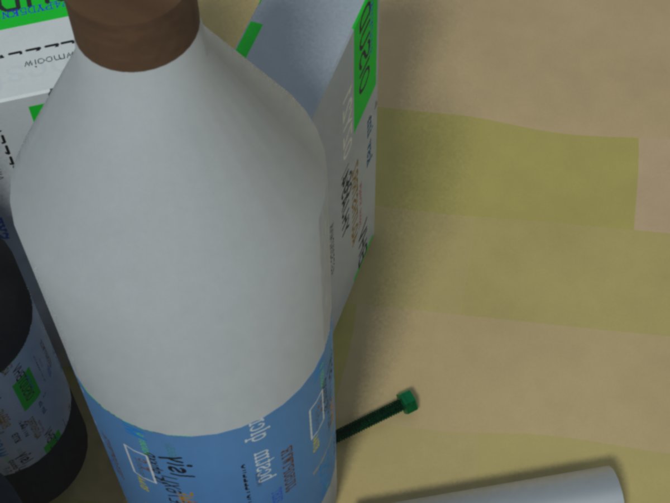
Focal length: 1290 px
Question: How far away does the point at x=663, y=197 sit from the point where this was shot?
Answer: 633 mm

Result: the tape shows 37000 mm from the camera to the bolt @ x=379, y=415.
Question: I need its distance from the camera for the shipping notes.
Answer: That 37000 mm doesn't fit this picture. I'd estimate 566 mm.

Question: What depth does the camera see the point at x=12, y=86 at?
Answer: 433 mm

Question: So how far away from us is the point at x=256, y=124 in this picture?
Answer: 329 mm

